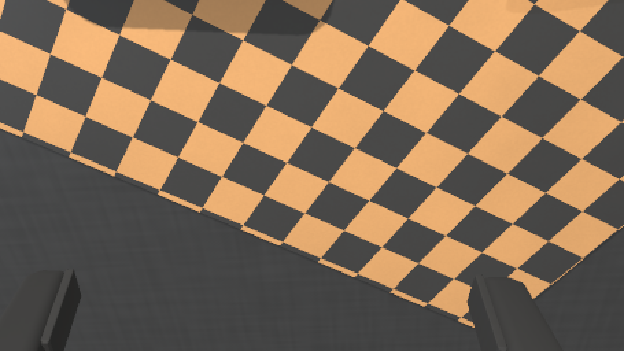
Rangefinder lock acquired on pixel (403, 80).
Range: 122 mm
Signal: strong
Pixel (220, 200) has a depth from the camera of 140 mm.
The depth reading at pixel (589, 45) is 118 mm.
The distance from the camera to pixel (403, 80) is 122 mm.
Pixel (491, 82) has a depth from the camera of 123 mm.
